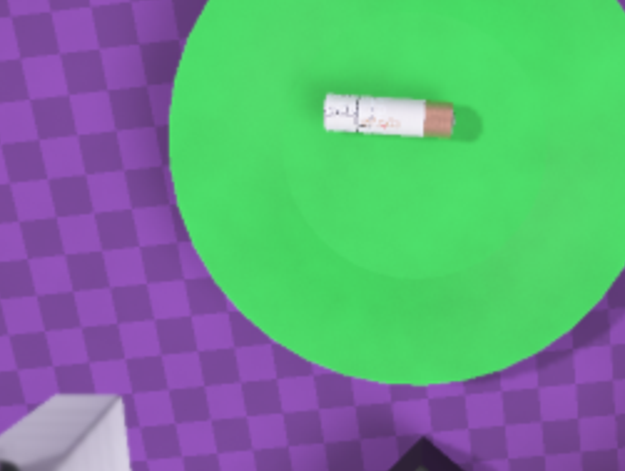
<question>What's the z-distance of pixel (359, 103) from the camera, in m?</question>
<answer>0.332 metres.</answer>
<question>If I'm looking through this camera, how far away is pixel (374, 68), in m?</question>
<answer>0.341 metres.</answer>
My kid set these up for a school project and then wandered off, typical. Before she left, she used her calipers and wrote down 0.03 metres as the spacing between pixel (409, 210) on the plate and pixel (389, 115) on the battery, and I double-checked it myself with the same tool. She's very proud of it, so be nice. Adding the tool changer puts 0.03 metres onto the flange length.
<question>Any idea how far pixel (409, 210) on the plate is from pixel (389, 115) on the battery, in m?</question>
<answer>0.03 metres.</answer>
